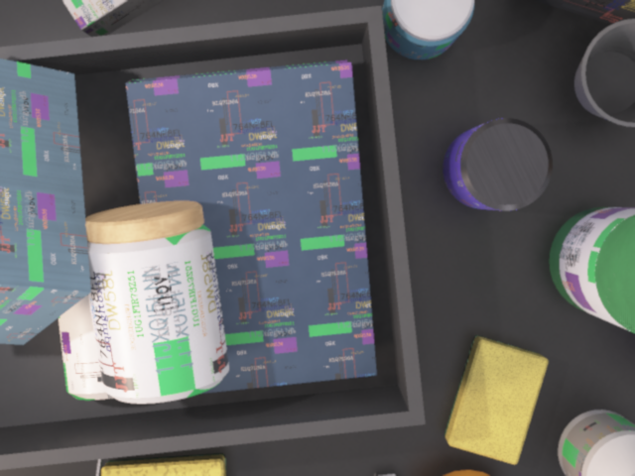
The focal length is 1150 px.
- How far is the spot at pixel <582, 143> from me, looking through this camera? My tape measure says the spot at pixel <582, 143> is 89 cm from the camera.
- 89 cm
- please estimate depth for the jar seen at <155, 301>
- approx. 72.3 cm
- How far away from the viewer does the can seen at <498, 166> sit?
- approx. 77.5 cm
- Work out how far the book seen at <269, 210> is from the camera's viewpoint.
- approx. 80.3 cm
